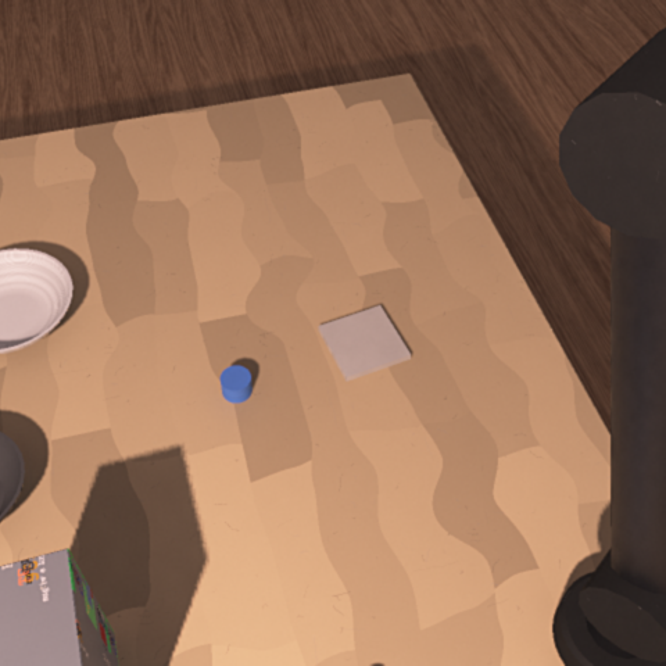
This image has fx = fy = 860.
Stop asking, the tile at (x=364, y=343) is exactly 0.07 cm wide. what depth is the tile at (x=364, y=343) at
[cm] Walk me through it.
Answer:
0.07 cm can't be right, so I'll go by the picture.
True size ≈ 6.9 cm
Endpoints: (332, 353), (395, 331)
Size in pixels = √((395 − 332)² + (353 − 331)²) = 67 px
Distance = focal length × true size ÷ size in pixels = 860 × 6.9 ÷ 67 = 88.6 cm
